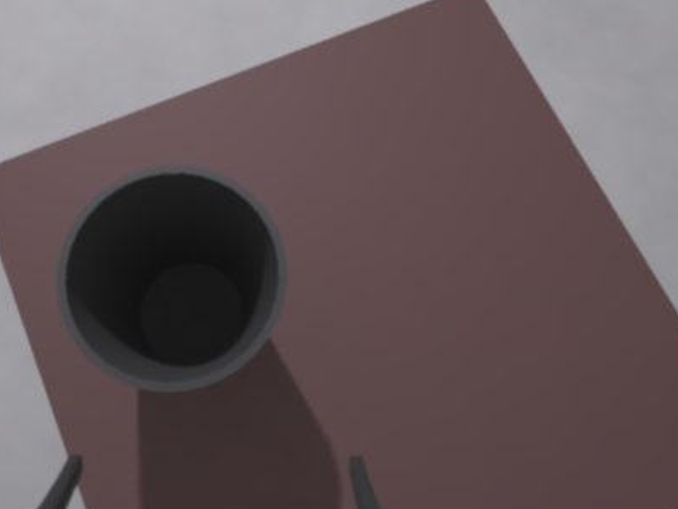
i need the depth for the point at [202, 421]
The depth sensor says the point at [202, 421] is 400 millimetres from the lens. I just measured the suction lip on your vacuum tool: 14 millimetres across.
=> 400 millimetres
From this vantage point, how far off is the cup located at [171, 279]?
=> 411 millimetres
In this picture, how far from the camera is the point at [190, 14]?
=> 460 millimetres
